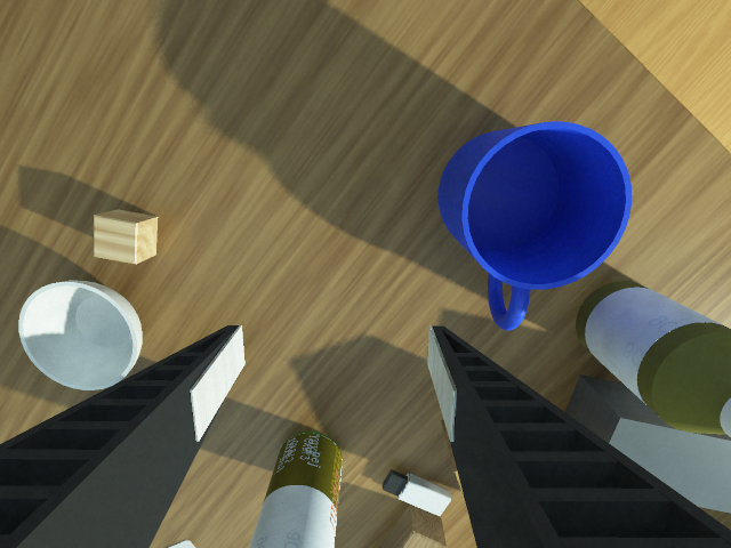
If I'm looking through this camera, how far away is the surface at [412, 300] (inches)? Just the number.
12.4
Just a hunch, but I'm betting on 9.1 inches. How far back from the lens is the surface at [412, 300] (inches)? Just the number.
12.4
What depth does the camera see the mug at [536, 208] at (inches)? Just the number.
11.4
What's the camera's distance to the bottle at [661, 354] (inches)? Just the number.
9
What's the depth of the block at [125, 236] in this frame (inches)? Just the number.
10.9
